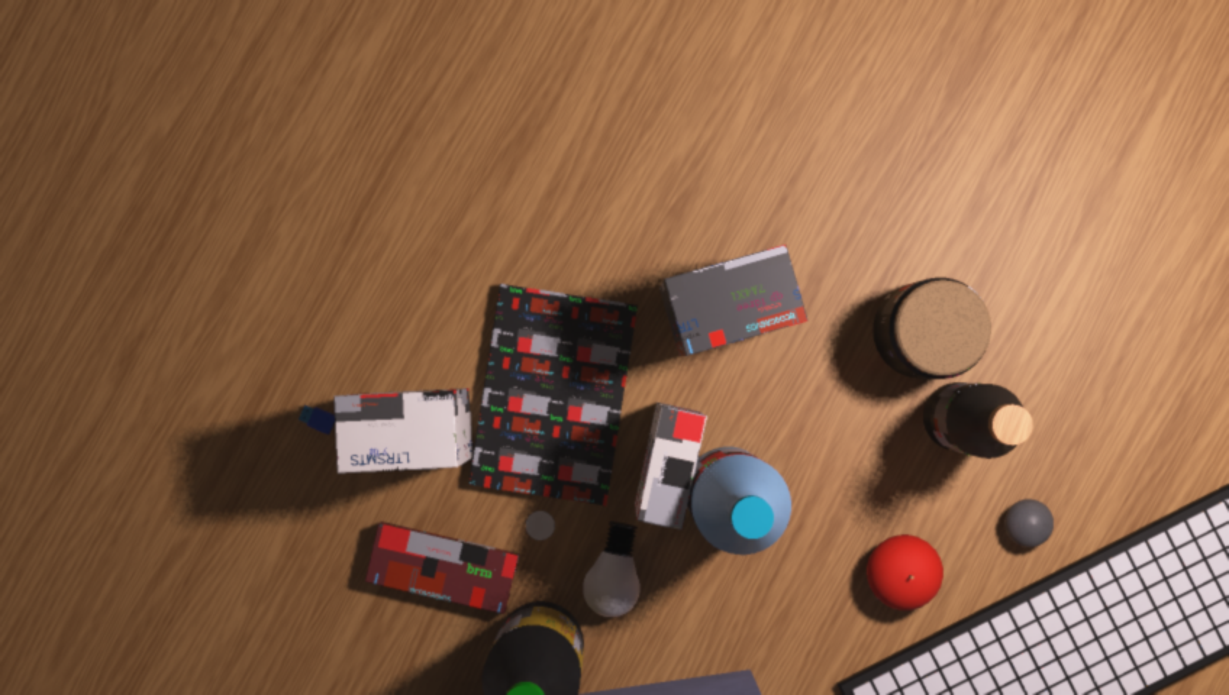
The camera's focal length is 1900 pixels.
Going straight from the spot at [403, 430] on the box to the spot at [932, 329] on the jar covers 0.43 m.
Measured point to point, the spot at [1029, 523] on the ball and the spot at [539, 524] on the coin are 0.42 m apart.
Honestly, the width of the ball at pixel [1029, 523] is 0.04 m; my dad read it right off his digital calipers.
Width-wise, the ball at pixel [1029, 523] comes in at 0.04 m.
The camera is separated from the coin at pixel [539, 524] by 1.66 m.
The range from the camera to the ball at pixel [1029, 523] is 1.62 m.
